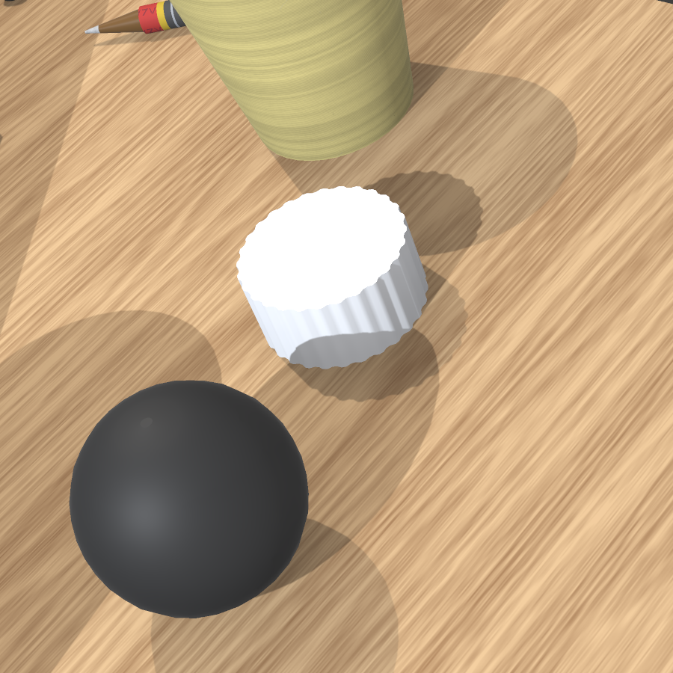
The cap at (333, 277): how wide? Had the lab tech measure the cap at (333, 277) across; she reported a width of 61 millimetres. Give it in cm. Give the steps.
True span = 6.1 cm (from the question)
There's nothing to calculate: the width is 6.1 cm.
